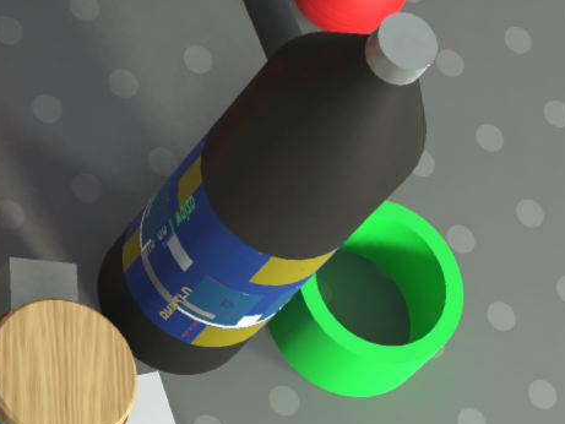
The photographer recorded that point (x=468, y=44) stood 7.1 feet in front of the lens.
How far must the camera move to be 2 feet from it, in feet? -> 5.1 feet
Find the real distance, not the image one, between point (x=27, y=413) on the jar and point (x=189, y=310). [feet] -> 0.5 feet
